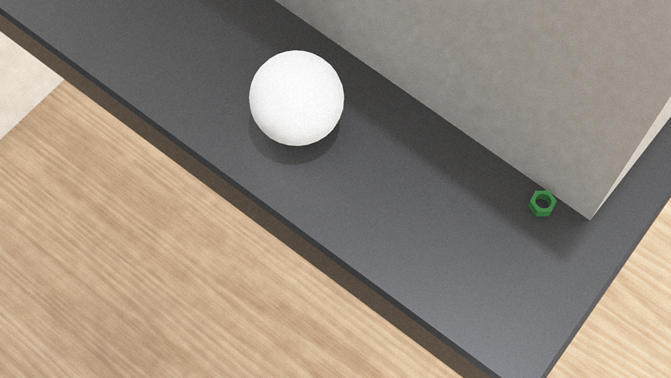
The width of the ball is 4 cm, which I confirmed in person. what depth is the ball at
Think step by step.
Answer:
Real size = 4.0 cm (from the question)
Opposite edges: (249, 104), (343, 92)
Apparent size = sqrt((343 - 249)^2 + (104 - 92)^2) = 95 px
Focal length: about 880 px
Depth = focal length * real size / apparent size = 880 * 4.0 / 95 = 37.1 cm
